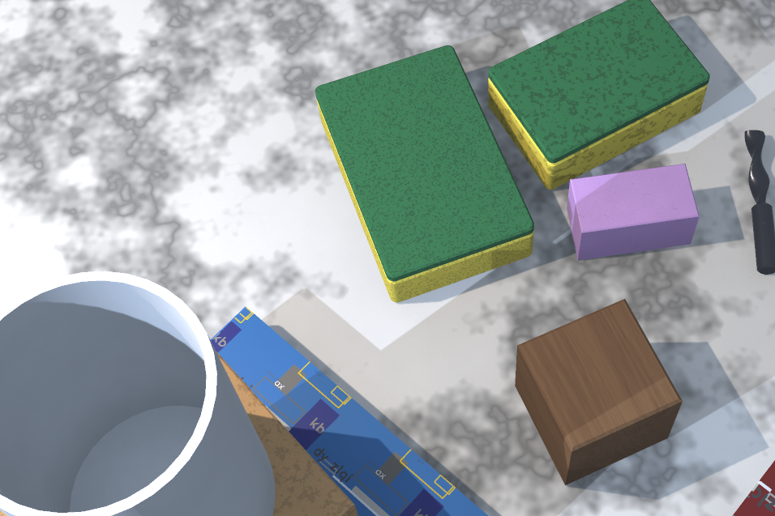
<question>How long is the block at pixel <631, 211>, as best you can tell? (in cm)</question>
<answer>6</answer>
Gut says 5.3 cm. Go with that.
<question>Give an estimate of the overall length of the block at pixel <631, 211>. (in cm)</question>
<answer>6</answer>
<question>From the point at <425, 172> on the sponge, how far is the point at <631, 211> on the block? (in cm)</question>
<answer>10</answer>
